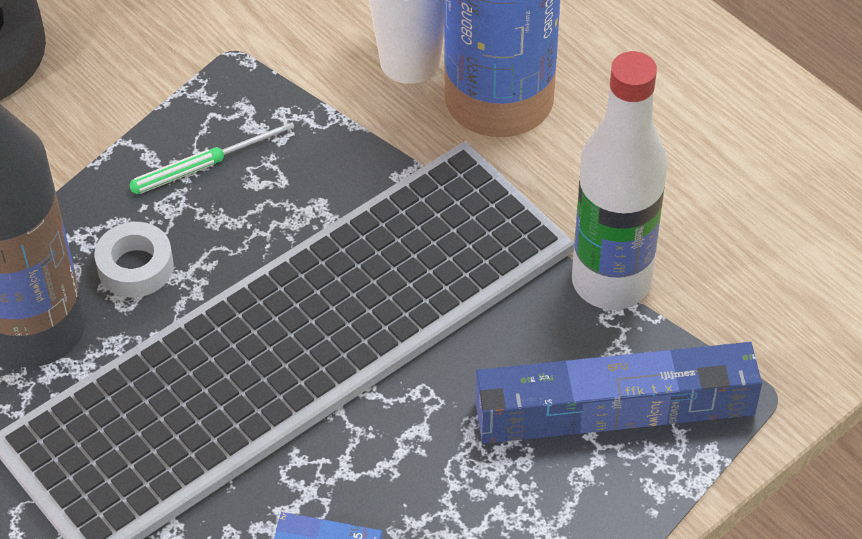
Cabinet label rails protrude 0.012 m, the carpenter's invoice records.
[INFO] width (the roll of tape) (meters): 0.06
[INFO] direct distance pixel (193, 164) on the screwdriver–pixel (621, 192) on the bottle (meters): 0.36
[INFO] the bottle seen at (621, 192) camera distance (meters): 1.42
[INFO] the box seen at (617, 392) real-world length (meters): 0.2
